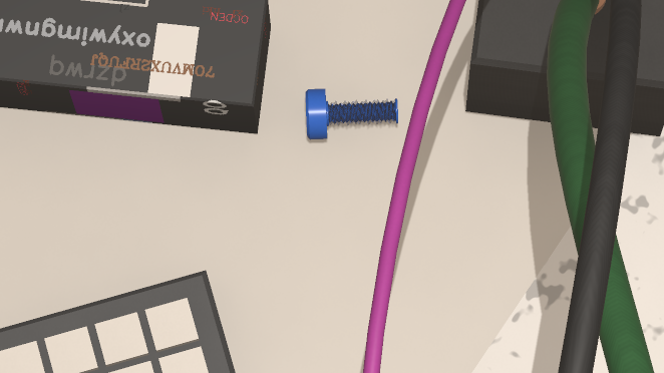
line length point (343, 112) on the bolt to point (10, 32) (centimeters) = 12.7
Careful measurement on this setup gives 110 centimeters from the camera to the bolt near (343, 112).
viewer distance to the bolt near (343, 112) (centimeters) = 110
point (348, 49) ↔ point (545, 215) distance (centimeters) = 10.4
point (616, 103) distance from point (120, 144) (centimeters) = 30
